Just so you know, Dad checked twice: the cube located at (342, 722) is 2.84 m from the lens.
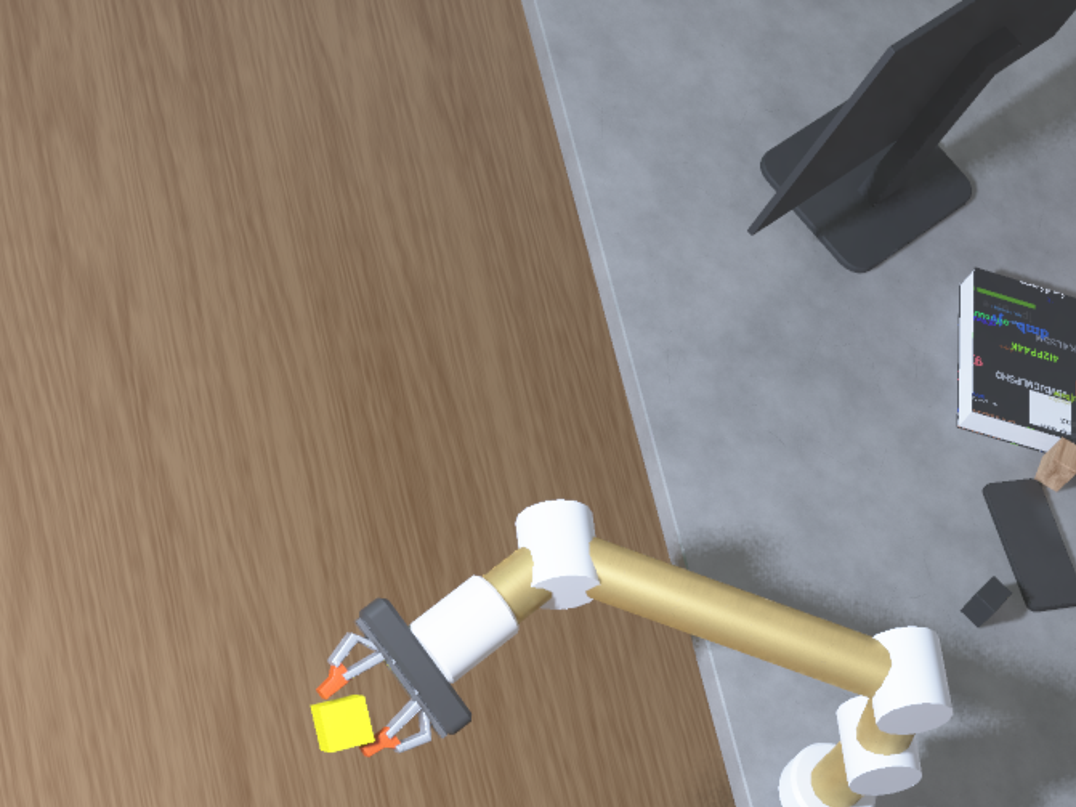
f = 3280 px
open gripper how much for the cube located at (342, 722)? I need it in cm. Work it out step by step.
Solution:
Depth ≈ 284.0 cm (given)
Edge pixels: (317, 729), (368, 716)
Apparent span = √((368 - 317)² + (729 - 716)²) = 53 px
Real span = depth · apparent span / focal length = 284.0 · 53 / 3280 = 4.6 cm
